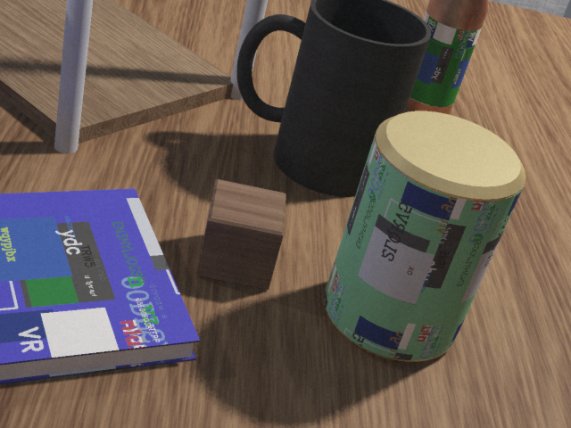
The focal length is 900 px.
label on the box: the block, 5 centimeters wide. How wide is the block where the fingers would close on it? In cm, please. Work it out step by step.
Actual span: about 5.0 cm (as stated)
Answer: 5.0 cm
